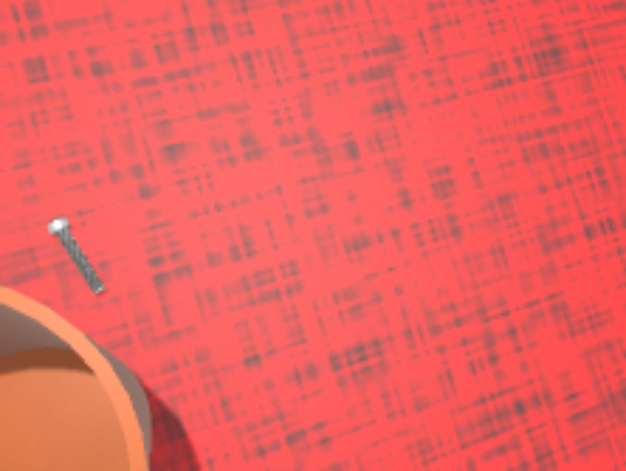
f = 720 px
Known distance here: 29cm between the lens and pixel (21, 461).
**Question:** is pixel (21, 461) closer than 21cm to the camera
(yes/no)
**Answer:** no

